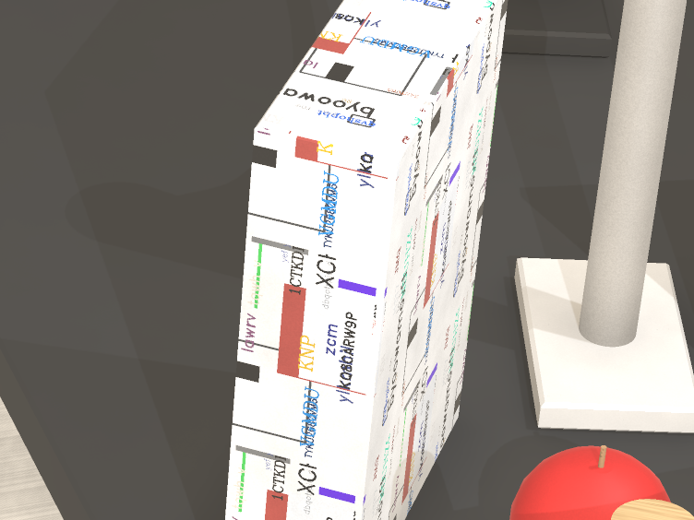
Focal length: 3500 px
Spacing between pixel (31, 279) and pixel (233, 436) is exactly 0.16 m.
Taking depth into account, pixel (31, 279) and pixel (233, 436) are 0.16 m apart.
